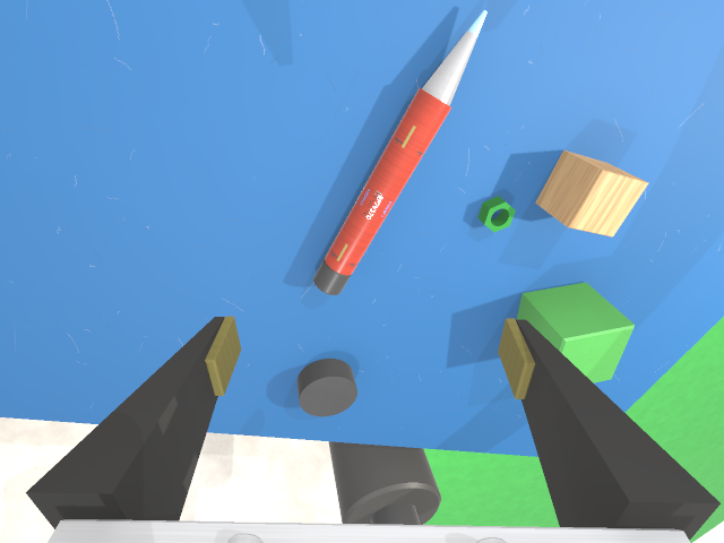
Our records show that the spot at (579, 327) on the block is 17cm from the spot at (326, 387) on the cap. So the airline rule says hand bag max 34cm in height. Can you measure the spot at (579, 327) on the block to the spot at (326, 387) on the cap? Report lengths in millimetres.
170 mm

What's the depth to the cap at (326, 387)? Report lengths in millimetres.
284 mm

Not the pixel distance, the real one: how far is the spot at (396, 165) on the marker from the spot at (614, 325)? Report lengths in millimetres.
179 mm

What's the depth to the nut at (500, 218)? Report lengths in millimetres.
254 mm

